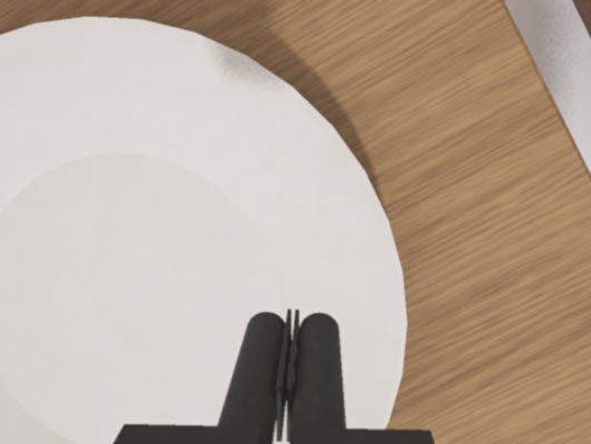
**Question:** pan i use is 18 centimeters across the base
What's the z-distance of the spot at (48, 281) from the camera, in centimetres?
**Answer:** 22.3 centimeters

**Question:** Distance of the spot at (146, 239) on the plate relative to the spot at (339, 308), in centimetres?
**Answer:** 7.8 centimeters

